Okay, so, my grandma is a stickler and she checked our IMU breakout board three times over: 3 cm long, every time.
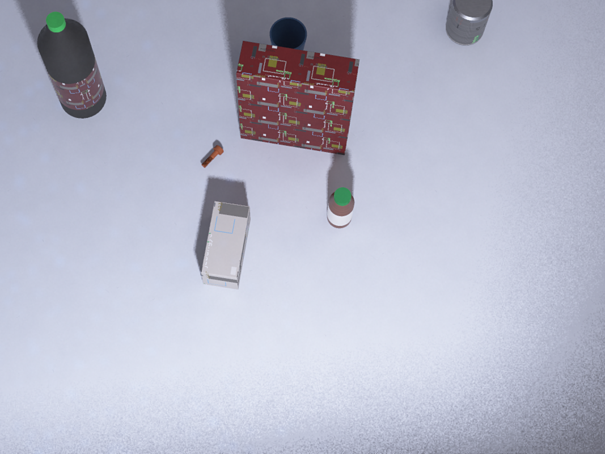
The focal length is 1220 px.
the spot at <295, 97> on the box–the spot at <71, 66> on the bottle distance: 39 cm
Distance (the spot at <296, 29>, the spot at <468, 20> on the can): 32 cm
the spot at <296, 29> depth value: 227 cm
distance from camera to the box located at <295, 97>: 207 cm
